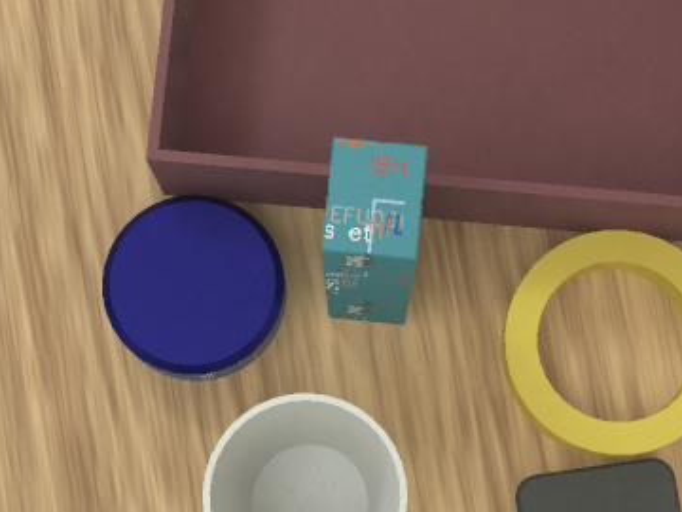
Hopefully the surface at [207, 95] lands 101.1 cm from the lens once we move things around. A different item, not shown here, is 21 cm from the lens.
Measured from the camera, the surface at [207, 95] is 87.1 cm away.
